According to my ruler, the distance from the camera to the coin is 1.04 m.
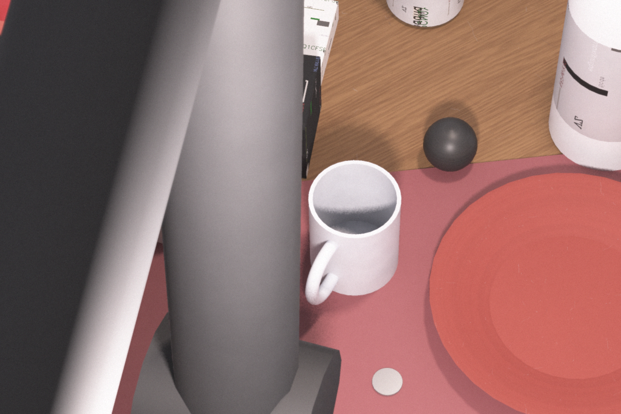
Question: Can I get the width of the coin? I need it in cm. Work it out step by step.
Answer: Distance from the camera ≈ 104.0 cm (your figure)
Edges: (372, 382), (402, 382)
Apparent span = 402 - 372 = 30 px
Focal length ≈ 1830 px
Actual span = distance from the camera * apparent span / focal length = 104.0 * 30 / 1830 = 1.7 cm
